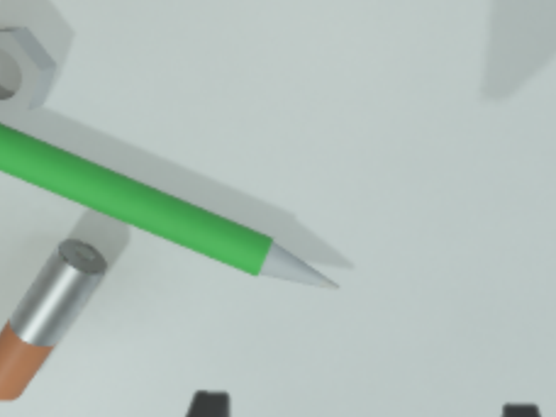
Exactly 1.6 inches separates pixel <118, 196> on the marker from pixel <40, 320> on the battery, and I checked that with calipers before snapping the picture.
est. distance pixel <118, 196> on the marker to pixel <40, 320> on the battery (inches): 1.6
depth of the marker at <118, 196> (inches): 7.6
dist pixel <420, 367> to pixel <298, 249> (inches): 1.9
